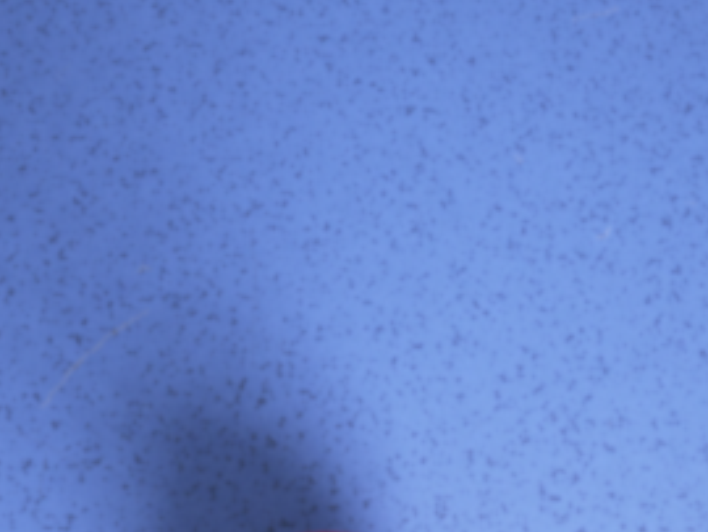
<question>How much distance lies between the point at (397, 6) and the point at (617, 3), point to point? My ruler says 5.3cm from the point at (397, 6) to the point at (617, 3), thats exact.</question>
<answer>5.3cm</answer>
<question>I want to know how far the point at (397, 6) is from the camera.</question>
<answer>Approximately 18.4cm</answer>
